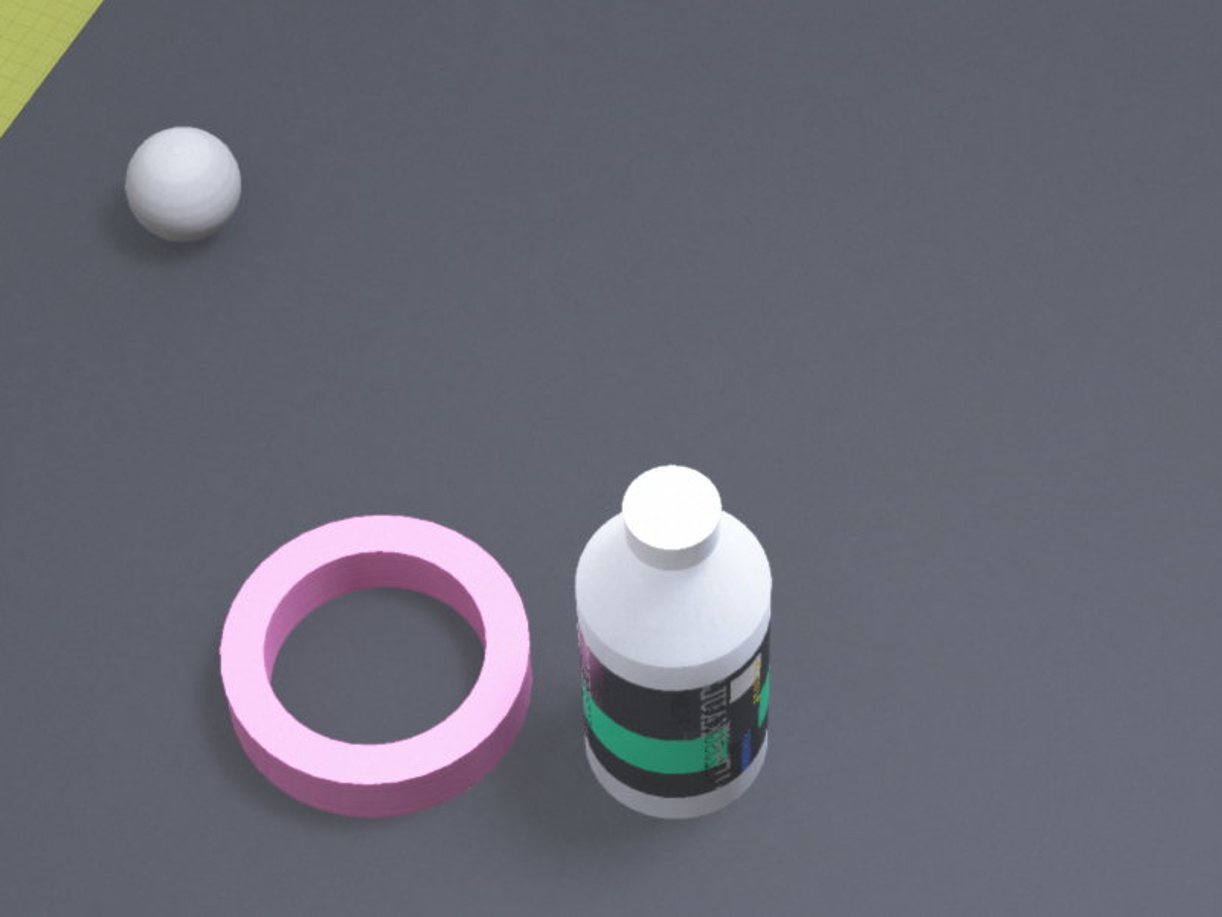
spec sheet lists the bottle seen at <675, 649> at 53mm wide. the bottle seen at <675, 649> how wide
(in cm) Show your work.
Real size = 5.3 cm, as given
There's nothing to calculate: the width is 5.3 cm.
